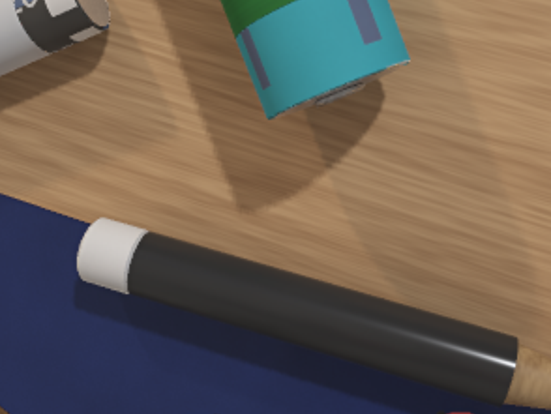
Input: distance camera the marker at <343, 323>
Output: 171 mm.
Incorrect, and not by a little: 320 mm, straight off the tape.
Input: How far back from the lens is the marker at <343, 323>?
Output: 320 mm.
